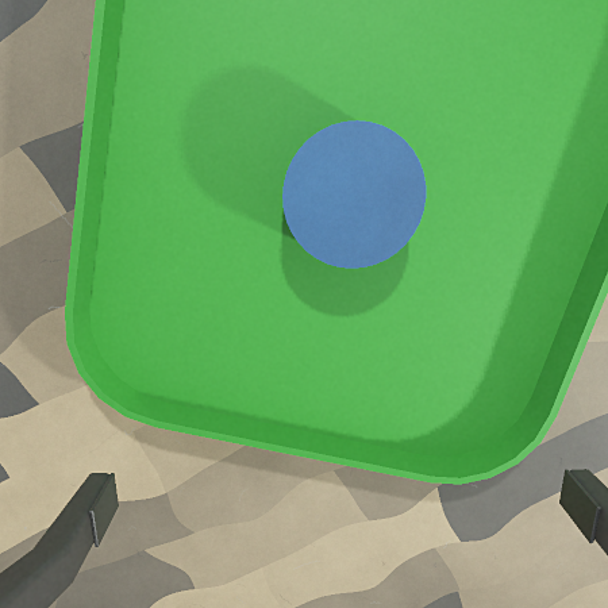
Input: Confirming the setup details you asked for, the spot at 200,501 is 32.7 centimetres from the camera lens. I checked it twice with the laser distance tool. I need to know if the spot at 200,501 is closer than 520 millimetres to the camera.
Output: yes
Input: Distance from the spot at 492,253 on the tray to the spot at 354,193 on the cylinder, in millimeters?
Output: I get 91 millimetres.
